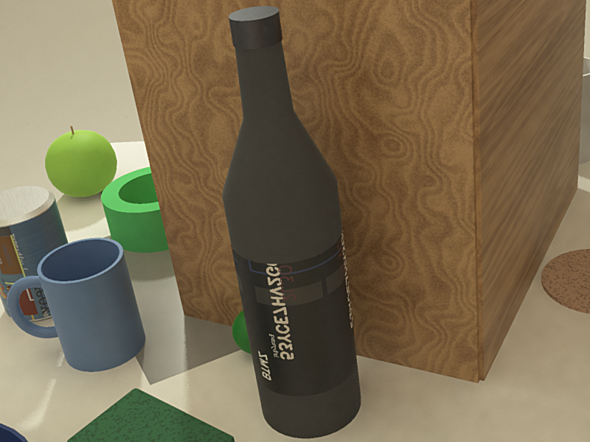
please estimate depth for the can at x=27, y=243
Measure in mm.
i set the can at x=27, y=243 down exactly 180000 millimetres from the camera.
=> It looks closer to 737 millimetres, so I'd double-check that 180000 millimetres.
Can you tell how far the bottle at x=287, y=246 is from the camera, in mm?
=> roughly 522 millimetres
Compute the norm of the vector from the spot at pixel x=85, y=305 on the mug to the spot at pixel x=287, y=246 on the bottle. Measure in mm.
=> roughly 225 millimetres
